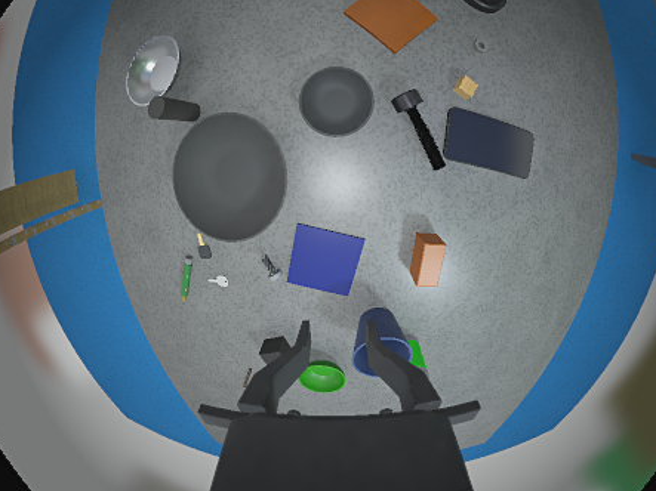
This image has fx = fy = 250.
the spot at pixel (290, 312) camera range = 418 mm
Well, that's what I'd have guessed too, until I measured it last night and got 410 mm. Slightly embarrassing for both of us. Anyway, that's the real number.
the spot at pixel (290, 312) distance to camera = 410 mm
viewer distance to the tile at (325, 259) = 362 mm
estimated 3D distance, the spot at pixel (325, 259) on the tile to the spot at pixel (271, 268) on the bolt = 80 mm
